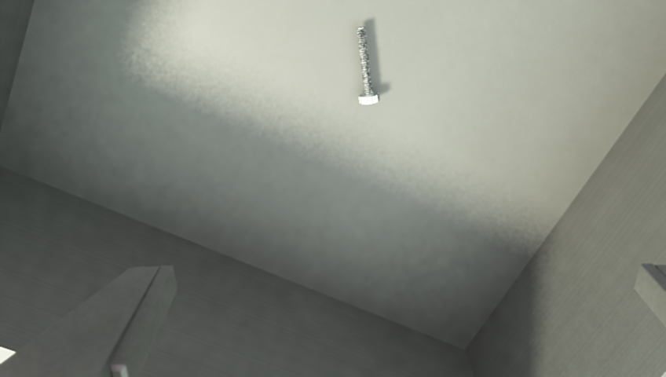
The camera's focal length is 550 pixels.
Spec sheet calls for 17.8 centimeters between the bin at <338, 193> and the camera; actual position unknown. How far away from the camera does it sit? 20.6 centimeters
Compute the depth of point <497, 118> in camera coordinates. 19.6 centimeters
